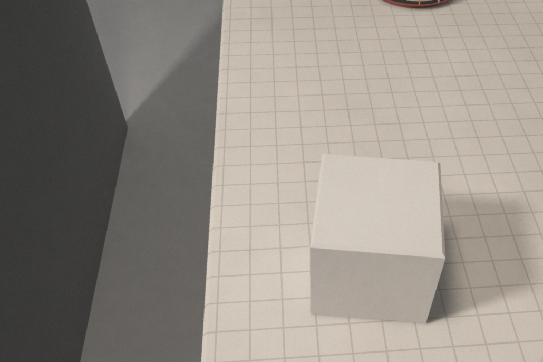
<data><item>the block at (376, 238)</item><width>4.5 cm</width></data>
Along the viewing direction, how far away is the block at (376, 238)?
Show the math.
True span ~ 4.5 cm (as stated)
Edges: (311, 233), (444, 243)
Span in pixels = sqrt((444 - 311)**2 + (243 - 233)**2) = 133 px
Focal length ~ 570 px
Distance from the camera = focal length * true span / span in pixels = 570 * 4.5 / 133 = 19.3 cm
